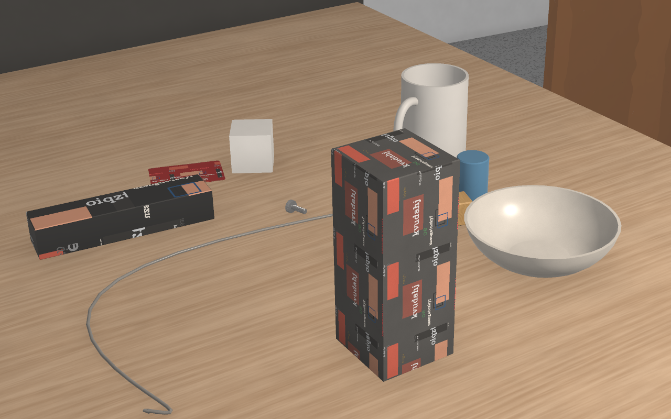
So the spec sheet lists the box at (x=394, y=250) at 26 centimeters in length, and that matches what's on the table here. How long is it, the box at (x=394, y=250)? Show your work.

True size ≈ 26.0 cm (your figure)
There's nothing to calculate: the length is 26.0 cm.
